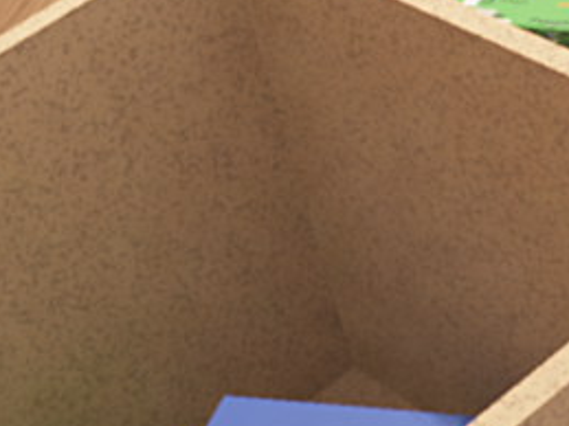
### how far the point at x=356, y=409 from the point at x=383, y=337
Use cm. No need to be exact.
9

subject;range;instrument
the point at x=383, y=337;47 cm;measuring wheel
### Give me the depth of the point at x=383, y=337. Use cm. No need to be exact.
47

